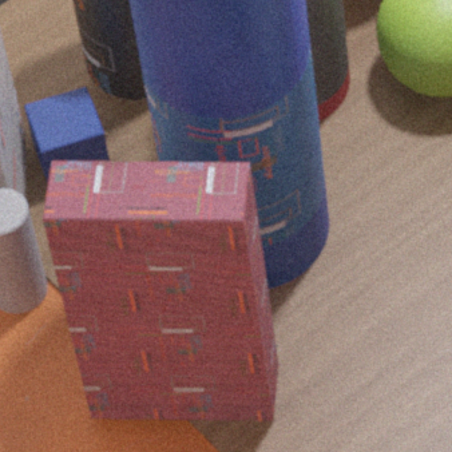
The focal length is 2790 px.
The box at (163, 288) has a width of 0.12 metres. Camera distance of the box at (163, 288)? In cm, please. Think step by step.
True size ≈ 12.0 cm, as given
Edges: (60, 290), (268, 290)
Size in the image = 268 − 60 = 208 px
Distance from the camera = focal length × true size ÷ size in the image = 2790 × 12.0 ÷ 208 = 161.0 cm
